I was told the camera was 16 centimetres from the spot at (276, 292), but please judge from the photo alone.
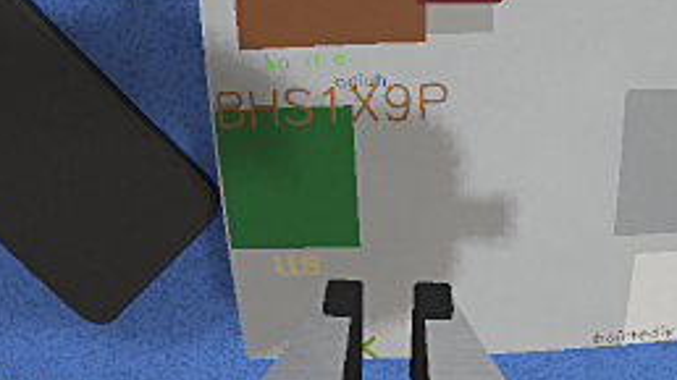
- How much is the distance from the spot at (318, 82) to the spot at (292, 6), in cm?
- Approximately 2 centimetres
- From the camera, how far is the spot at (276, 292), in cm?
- Approximately 19.1 centimetres
